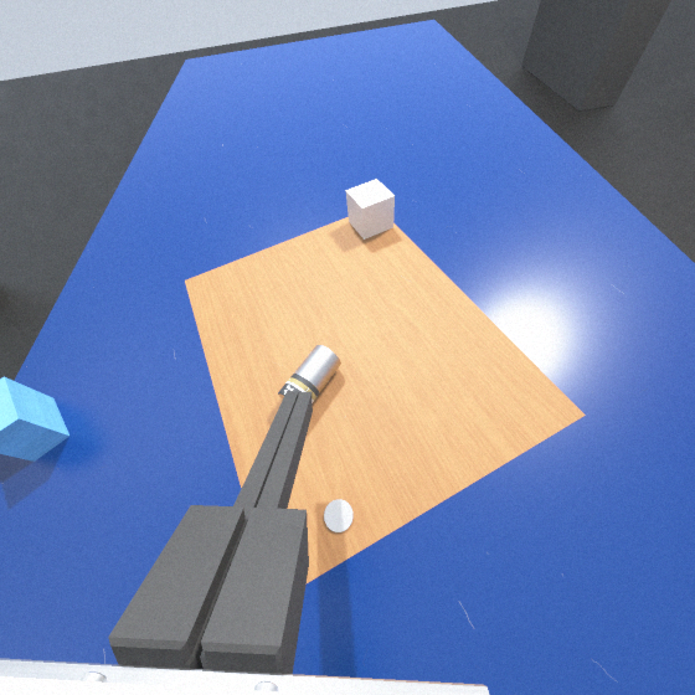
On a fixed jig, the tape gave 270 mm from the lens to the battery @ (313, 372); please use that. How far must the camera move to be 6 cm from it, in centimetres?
21 cm
